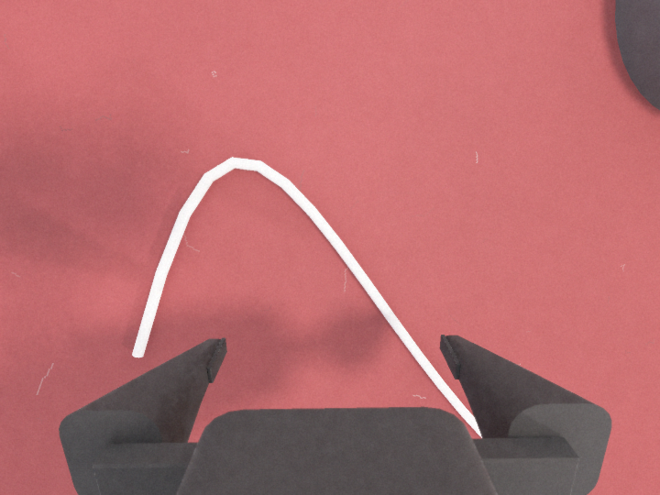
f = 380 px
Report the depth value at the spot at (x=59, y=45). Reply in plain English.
Roughly 12 centimetres from the viewpoint.
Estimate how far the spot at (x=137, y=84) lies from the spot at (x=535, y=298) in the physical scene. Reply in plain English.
Close to 17.4 centimetres.
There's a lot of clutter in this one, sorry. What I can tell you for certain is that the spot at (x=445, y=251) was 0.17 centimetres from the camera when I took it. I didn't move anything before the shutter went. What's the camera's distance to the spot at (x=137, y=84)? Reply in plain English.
About 12.5 centimetres.
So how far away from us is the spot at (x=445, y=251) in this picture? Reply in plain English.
It looks closer to 15.4 centimetres, so I'd double-check that 0.17 centimetres.
